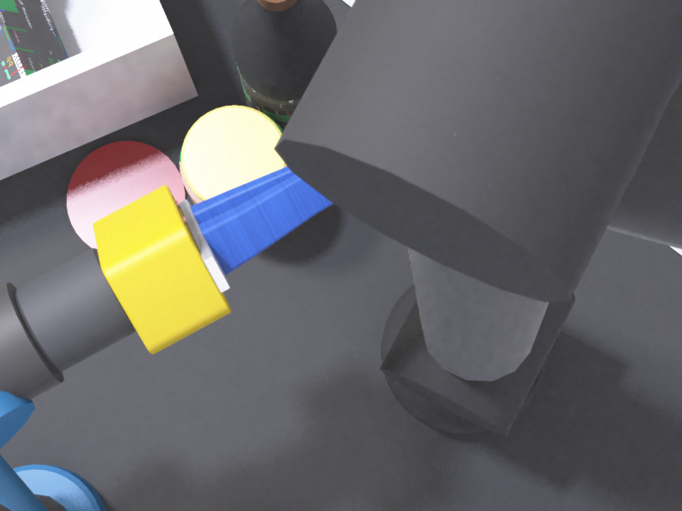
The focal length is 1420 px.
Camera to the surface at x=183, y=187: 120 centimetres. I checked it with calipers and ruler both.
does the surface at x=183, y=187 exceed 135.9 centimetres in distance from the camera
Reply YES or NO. NO
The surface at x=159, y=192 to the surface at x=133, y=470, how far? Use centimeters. 40.4
